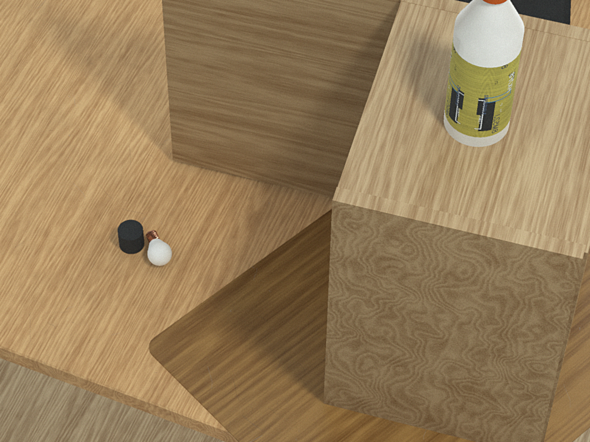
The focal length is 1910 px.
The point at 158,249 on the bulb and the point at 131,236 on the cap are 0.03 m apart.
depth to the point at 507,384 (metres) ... 1.63
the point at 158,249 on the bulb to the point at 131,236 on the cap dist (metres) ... 0.03
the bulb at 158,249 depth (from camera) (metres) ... 1.81
